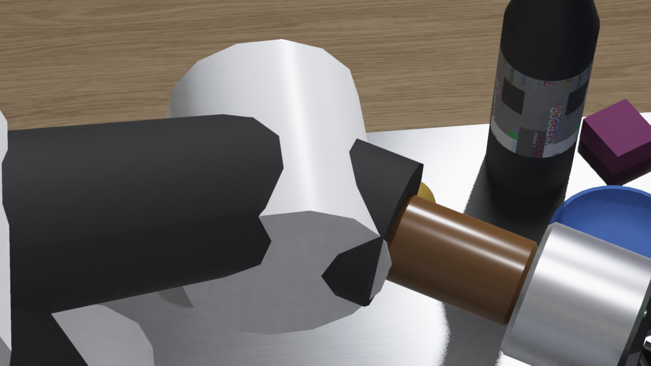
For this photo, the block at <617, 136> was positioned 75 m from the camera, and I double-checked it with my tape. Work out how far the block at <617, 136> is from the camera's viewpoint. 75 m can't be right. It looks like about 1.103 m.
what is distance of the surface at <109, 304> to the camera About 1.038 m.
